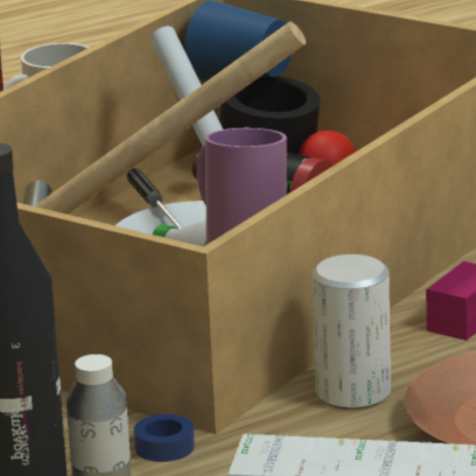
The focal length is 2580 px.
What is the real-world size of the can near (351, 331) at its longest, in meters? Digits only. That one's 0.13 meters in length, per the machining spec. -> 0.13
